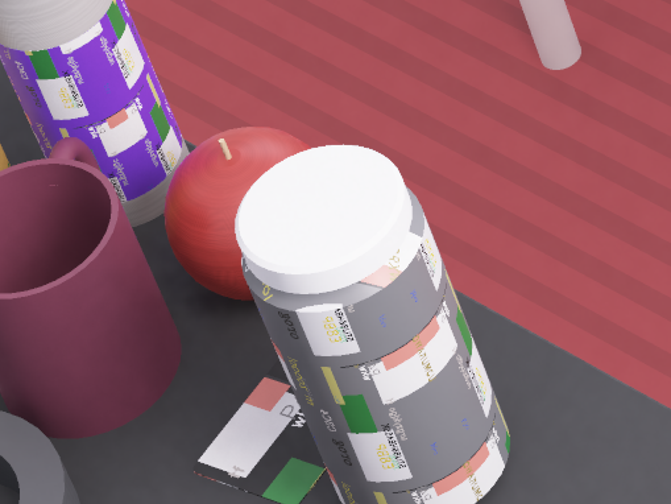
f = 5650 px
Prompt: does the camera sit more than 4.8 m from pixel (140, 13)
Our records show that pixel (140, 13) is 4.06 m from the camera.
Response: no

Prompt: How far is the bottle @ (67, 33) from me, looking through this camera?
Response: about 2.37 m

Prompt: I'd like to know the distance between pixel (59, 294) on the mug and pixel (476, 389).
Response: about 0.18 m

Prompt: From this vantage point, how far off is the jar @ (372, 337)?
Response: about 2.2 m

